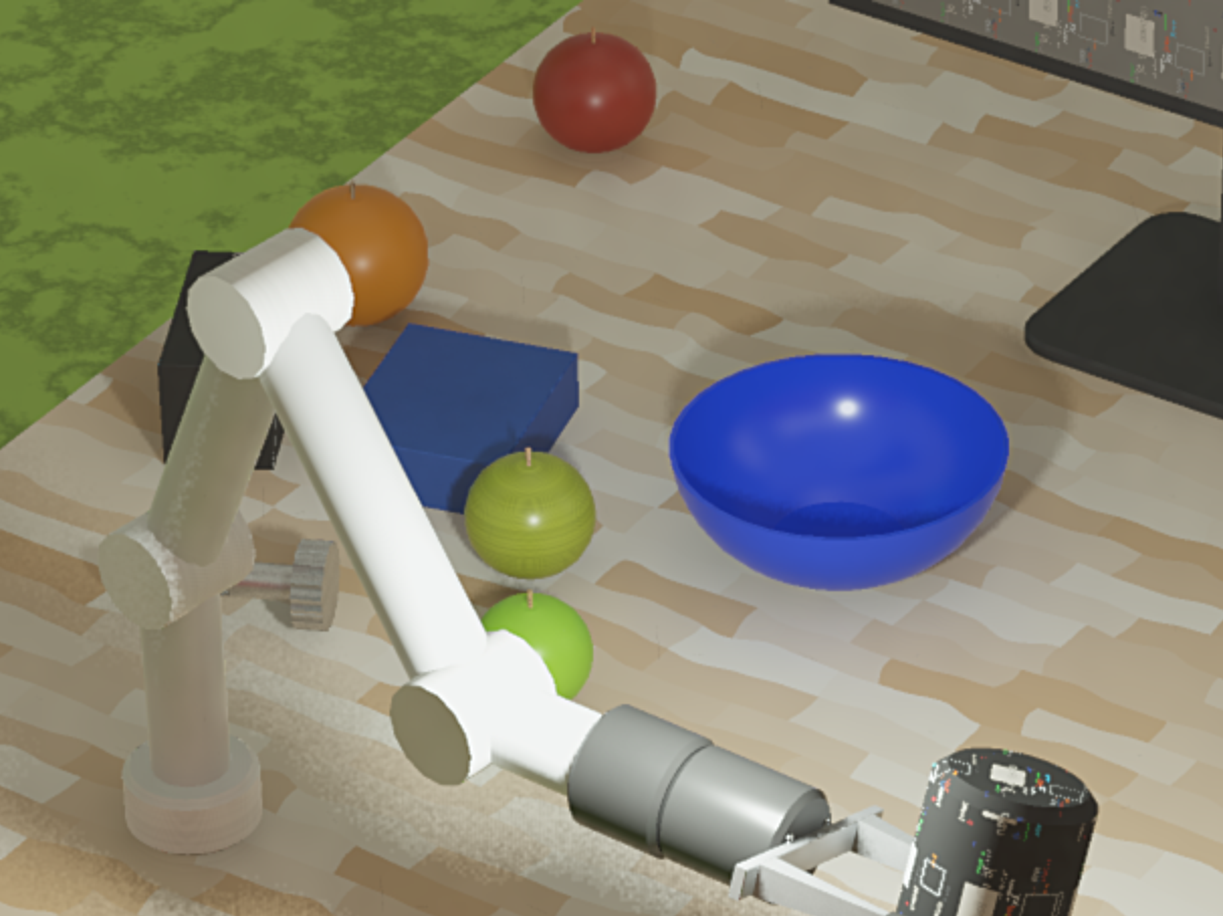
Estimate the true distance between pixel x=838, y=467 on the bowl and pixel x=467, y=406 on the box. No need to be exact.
Straight line: 0.2 meters.

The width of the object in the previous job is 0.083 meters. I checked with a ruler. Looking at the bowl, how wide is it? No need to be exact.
Just about 0.2 meters.

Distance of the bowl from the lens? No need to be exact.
Approximately 3.5 meters.

